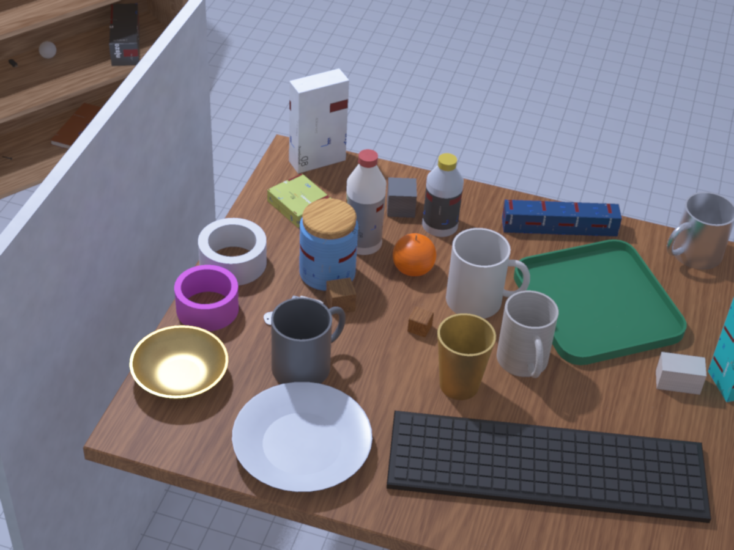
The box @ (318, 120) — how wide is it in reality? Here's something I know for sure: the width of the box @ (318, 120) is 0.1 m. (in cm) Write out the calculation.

Physical size = 10.0 cm, as given
So the width is 10.0 cm.
